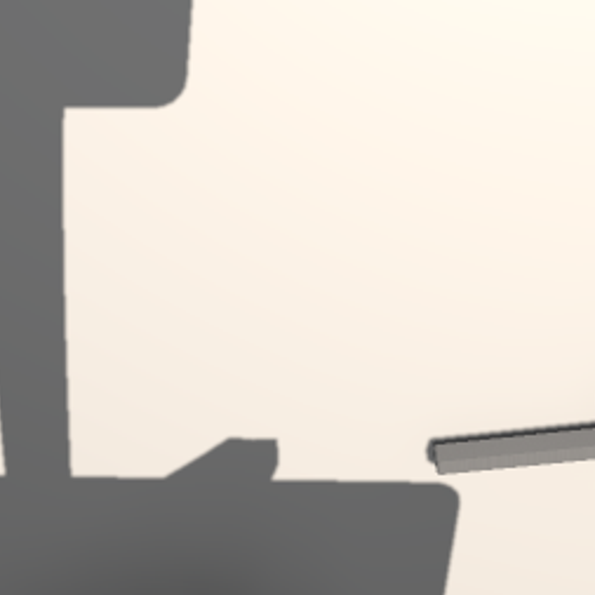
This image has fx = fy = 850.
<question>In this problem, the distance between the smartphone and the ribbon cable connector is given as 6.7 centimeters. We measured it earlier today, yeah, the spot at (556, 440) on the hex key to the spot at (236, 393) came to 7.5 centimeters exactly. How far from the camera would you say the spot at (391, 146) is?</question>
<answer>16.4 centimeters</answer>
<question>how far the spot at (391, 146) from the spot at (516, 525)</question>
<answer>10.9 centimeters</answer>
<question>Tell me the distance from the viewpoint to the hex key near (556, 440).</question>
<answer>19.3 centimeters</answer>
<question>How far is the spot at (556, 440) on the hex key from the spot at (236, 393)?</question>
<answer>7.5 centimeters</answer>
